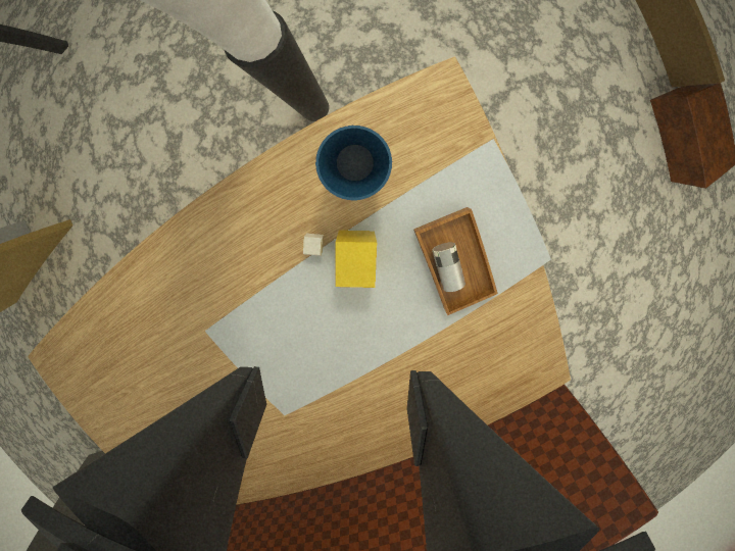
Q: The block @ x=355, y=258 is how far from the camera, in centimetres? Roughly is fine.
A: 40 centimetres
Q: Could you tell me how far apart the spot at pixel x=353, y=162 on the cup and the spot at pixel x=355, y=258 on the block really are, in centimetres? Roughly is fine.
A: 13 centimetres
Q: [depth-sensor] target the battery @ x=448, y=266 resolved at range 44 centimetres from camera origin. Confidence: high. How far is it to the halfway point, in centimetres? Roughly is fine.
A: 22 centimetres
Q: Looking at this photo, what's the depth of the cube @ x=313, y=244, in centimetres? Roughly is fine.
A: 44 centimetres
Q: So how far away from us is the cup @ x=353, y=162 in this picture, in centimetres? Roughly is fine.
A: 42 centimetres
